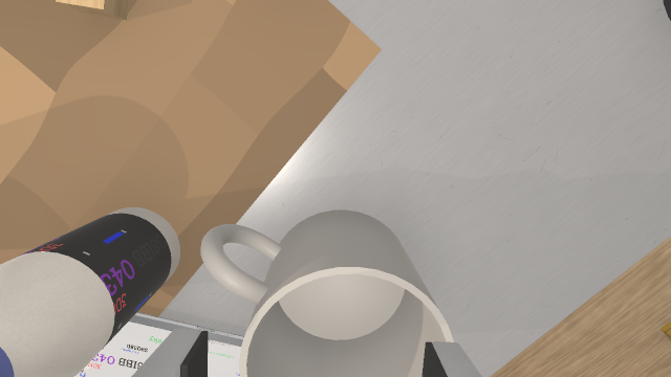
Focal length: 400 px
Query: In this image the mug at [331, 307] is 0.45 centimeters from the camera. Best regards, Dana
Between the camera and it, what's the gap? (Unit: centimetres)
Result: I think there's been a mix-up: it looks like 25.2 centimeters, not 0.45 centimeters.
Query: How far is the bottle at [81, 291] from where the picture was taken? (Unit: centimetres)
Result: Approx. 15.4 centimeters
